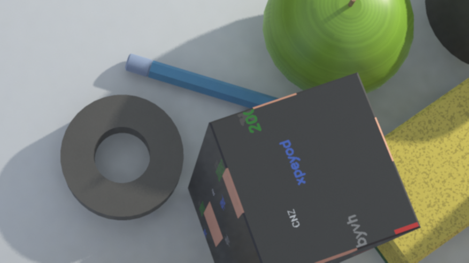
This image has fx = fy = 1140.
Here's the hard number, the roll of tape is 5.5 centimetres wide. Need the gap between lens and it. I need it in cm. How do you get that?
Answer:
Actual size ≈ 5.5 cm (as stated)
Edges: (60, 157), (183, 157)
Size in pixels = 183 − 60 = 123 px
Distance = focal length × actual size / size in pixels = 1140 × 5.5 / 123 = 51.0 cm
